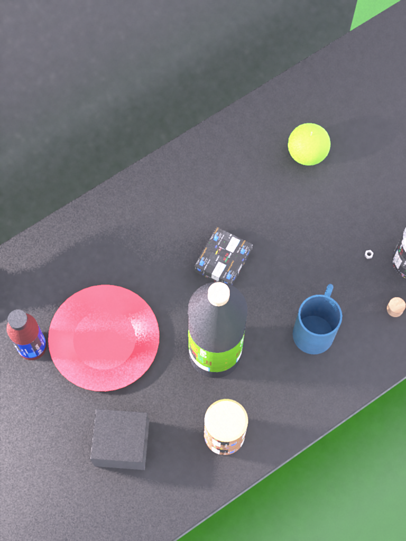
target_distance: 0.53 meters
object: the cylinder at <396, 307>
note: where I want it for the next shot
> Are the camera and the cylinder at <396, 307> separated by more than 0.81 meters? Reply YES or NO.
YES.
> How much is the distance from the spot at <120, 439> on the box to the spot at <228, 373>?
Approx. 0.22 meters.
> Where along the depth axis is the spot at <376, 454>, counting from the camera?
Approx. 2.33 meters.
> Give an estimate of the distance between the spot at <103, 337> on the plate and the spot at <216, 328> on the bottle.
Approx. 0.31 meters.
